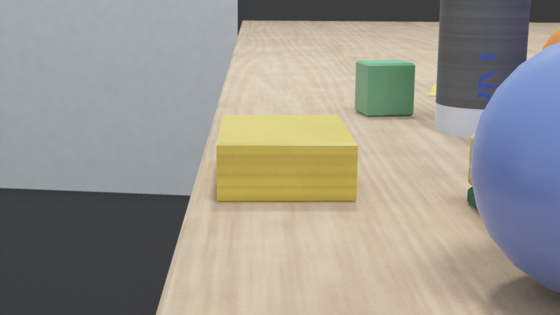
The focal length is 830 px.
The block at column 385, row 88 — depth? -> 0.489 m
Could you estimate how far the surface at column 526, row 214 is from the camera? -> 0.186 m
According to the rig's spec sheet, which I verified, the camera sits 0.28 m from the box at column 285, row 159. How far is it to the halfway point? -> 0.14 m
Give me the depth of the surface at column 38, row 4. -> 3.218 m
